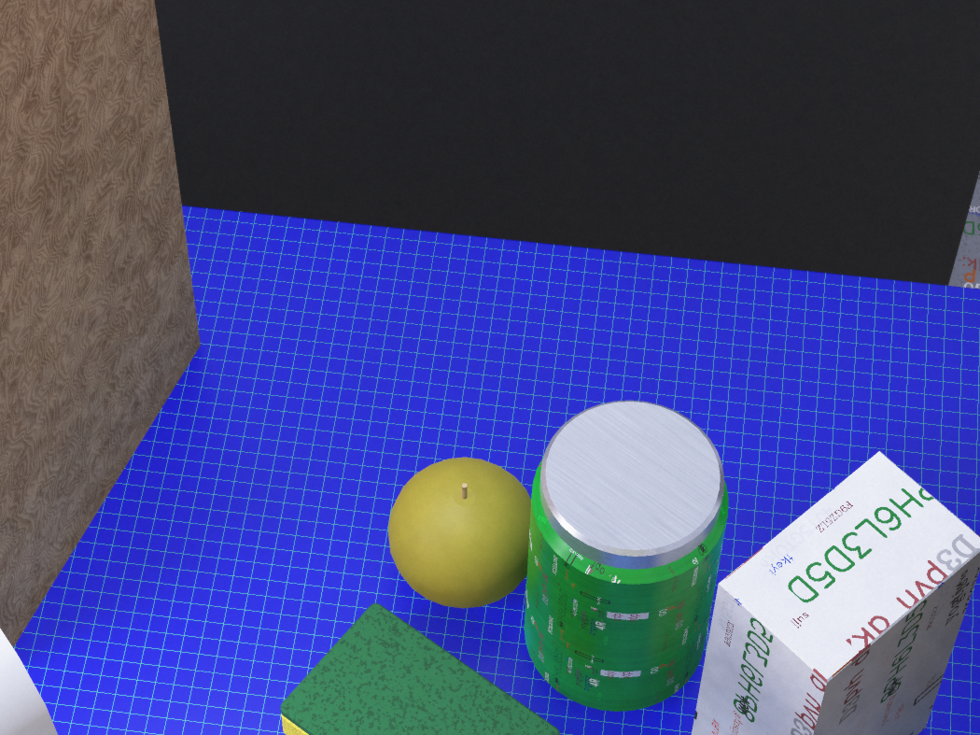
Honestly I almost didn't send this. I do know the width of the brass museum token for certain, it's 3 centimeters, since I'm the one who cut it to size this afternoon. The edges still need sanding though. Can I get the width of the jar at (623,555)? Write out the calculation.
Depth ≈ 115.9 cm
Edge pixels: (528, 547), (718, 564)
Size in the image = √((718 - 528)² + (564 - 547)²) = 191 px
Focal length ≈ 2640 px
True size = depth × size in the image / focal length = 115.9 × 191 / 2640 = 8.4 cm
